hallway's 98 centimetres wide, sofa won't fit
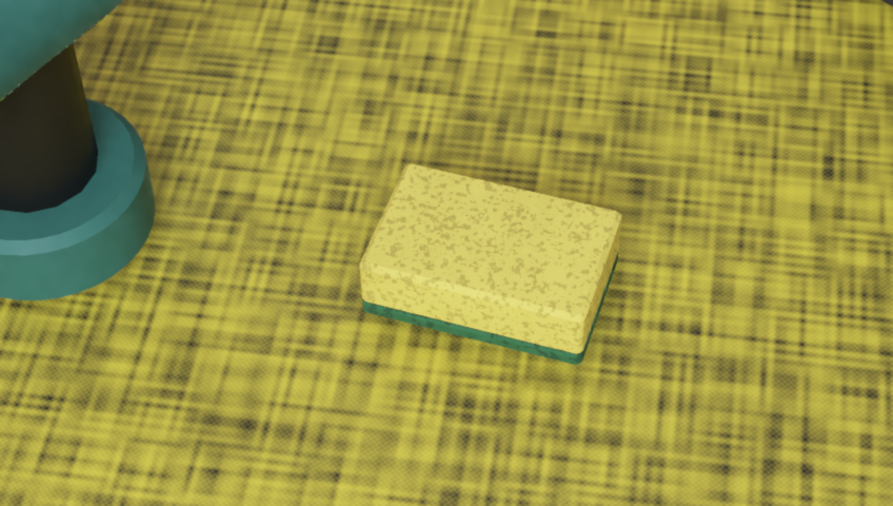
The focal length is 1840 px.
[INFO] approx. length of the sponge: 9 centimetres.
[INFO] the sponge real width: 6 centimetres.
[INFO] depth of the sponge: 69 centimetres.
